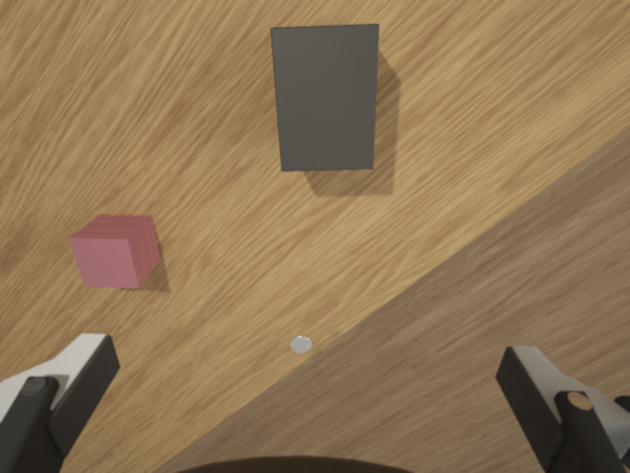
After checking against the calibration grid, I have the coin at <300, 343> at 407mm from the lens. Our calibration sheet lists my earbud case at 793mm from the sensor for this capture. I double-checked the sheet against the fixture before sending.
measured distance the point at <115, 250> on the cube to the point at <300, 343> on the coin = 209mm
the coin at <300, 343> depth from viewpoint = 407mm
